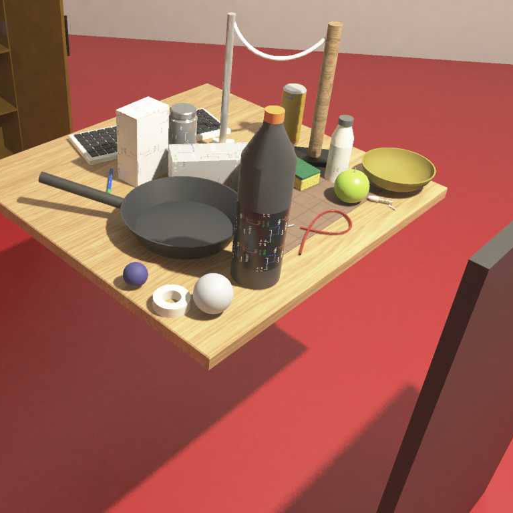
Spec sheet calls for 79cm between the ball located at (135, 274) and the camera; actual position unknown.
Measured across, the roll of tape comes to 6cm.
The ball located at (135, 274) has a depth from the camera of 111cm.
